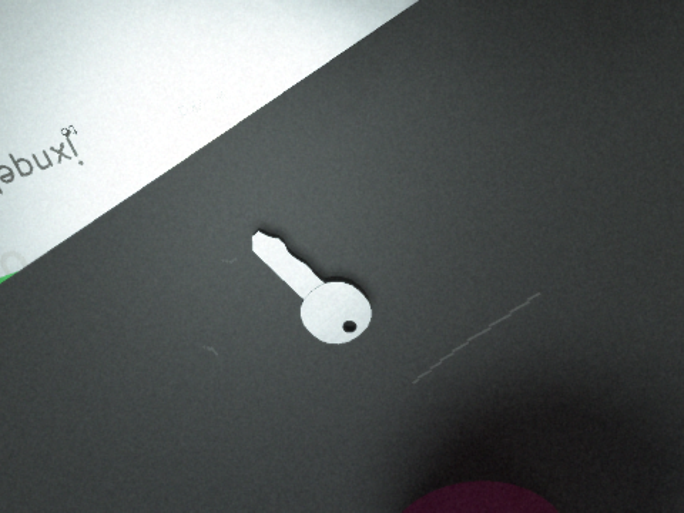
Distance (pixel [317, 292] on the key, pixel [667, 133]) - 10 centimeters
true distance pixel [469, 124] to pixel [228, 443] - 12 centimeters
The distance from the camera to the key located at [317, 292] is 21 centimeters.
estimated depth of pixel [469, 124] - 19 centimeters
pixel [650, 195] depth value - 20 centimeters
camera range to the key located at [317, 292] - 21 centimeters
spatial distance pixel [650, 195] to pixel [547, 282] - 3 centimeters
